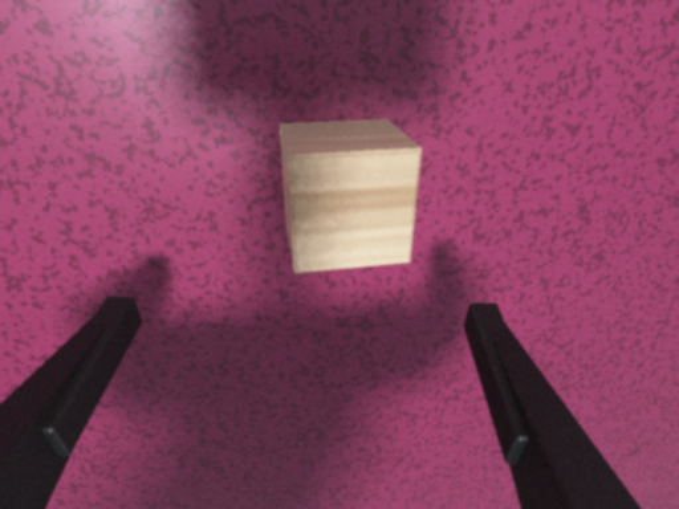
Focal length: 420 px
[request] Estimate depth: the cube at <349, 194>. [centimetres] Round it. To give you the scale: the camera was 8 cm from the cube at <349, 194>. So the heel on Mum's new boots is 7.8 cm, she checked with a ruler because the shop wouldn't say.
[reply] 8
